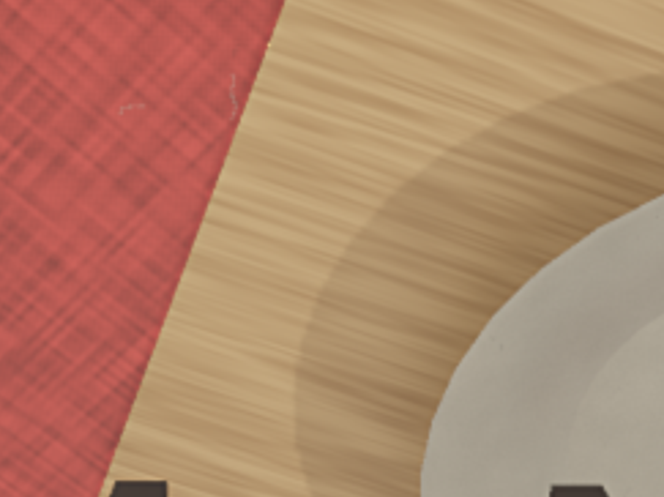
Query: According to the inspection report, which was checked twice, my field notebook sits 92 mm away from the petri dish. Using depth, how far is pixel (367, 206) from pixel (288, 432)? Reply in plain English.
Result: The straight-line distance between pixel (367, 206) and pixel (288, 432) is 75 mm.
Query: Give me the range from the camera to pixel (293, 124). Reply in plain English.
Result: Pixel (293, 124) has a depth from the camera of 283 mm.
